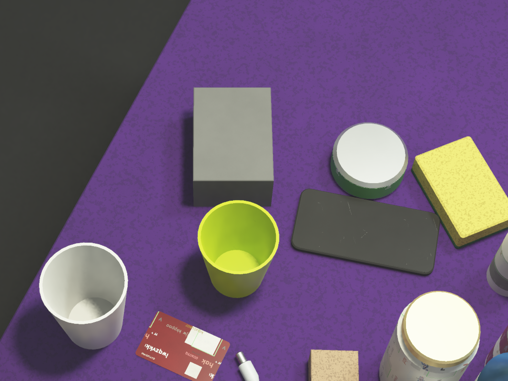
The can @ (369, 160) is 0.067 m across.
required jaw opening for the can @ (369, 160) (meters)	0.067
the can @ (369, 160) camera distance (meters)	0.98
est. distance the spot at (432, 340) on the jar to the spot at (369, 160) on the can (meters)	0.223
